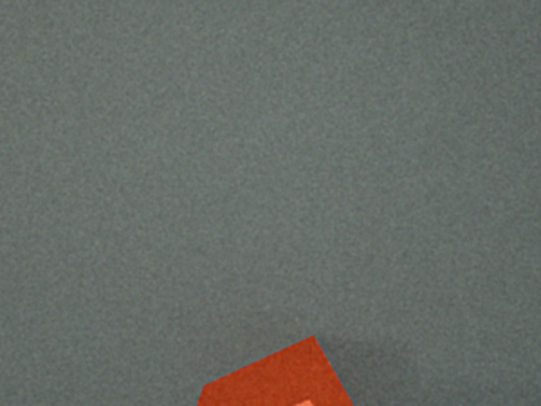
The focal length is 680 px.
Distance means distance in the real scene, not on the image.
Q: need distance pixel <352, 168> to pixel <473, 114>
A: 2.9 cm
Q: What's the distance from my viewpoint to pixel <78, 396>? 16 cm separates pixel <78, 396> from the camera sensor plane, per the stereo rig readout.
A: 16 cm
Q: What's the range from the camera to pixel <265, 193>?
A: 14.4 cm
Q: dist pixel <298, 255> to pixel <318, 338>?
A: 2 cm
